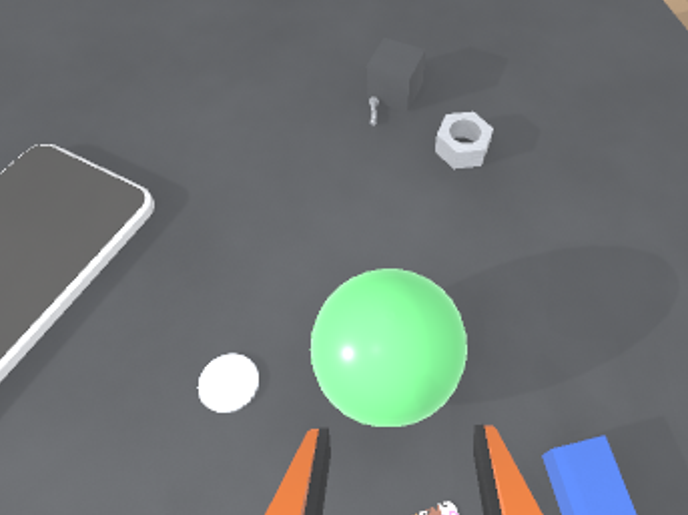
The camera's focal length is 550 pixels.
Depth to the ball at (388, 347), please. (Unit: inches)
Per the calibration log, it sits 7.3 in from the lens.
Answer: 7.3
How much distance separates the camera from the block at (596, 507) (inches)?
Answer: 7.7
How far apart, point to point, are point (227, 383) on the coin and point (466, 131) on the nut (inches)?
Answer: 7
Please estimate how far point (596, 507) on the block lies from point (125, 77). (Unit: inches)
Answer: 12.9
